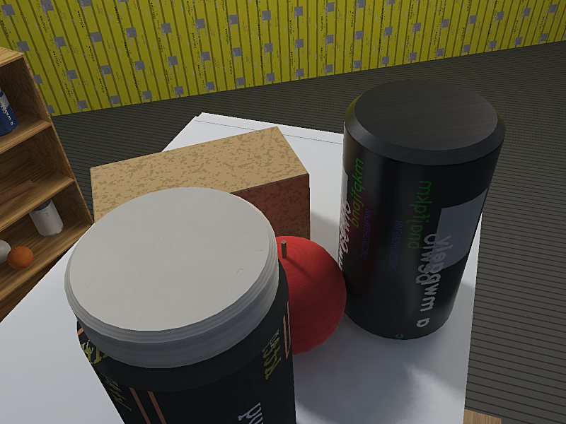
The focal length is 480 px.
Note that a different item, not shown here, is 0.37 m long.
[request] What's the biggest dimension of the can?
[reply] roughly 0.131 m
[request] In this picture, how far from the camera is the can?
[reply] roughly 0.194 m
